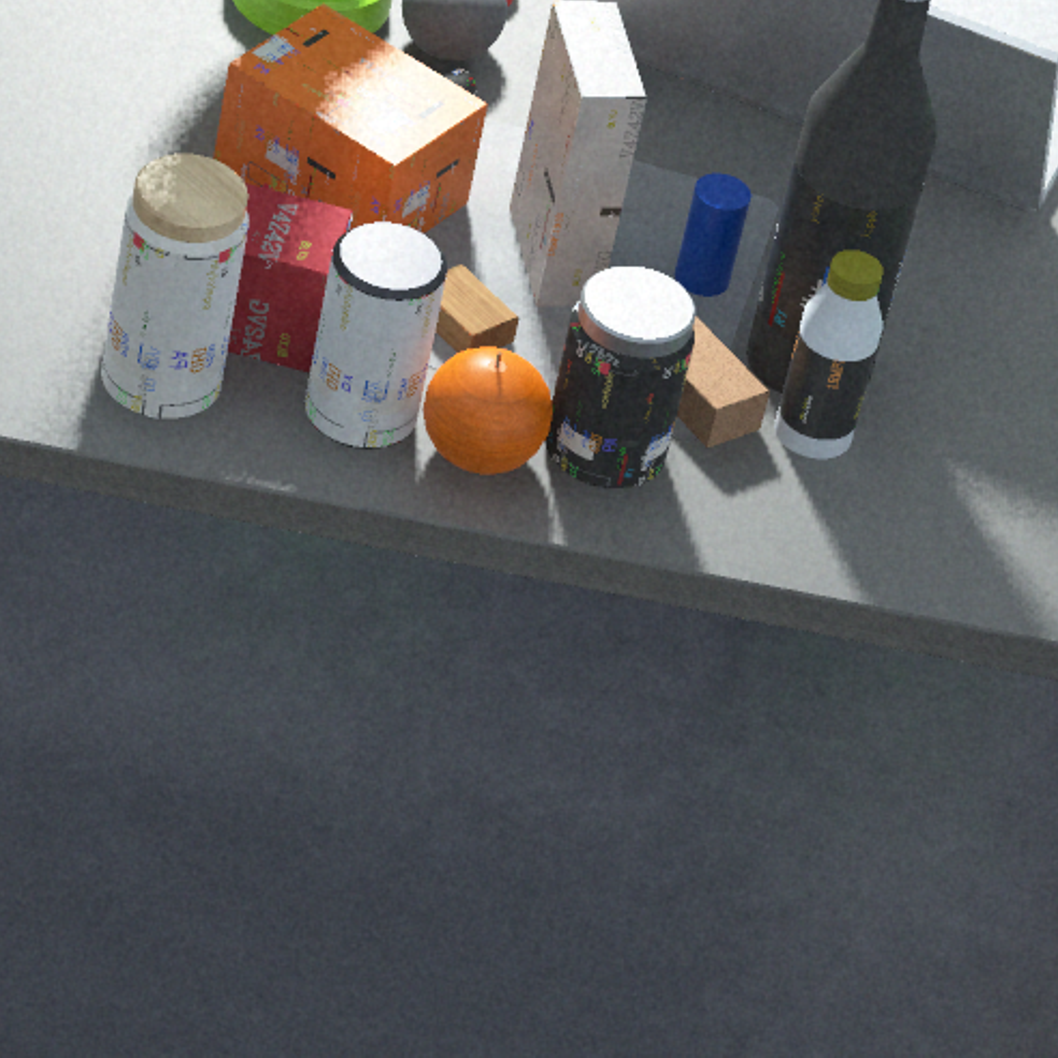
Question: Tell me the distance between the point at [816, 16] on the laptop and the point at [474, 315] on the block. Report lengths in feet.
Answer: 0.9 ft

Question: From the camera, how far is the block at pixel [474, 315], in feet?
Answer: 10.2 ft

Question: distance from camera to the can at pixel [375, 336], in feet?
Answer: 9.8 ft

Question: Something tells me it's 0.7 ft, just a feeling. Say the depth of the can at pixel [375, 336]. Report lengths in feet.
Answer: 9.8 ft

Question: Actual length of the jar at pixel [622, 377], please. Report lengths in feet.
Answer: 0.4 ft

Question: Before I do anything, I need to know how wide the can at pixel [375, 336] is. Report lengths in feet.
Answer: 0.2 ft

